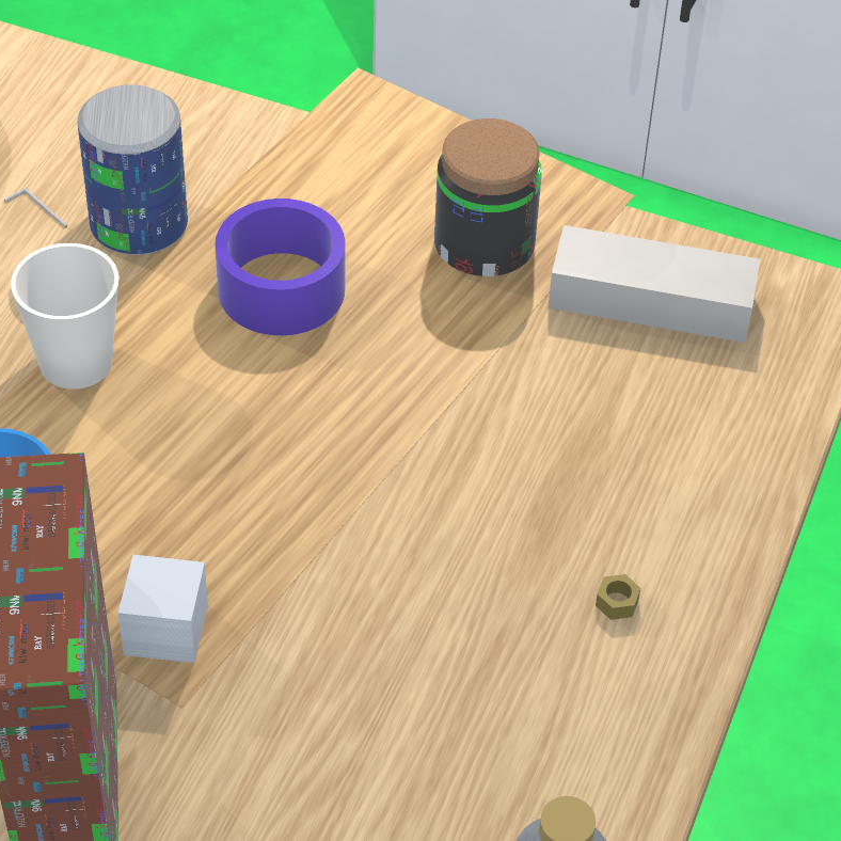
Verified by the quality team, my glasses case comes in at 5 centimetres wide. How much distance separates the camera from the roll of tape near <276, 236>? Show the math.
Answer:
Physical size ≈ 9.2 cm
Edges: (217, 267), (345, 267)
Size in pixels = 345 − 217 = 128 px
Focal length ≈ 2170 px
Distance from the camera = focal length × physical size ÷ size in pixels = 2170 × 9.2 ÷ 128 = 156.0 cm
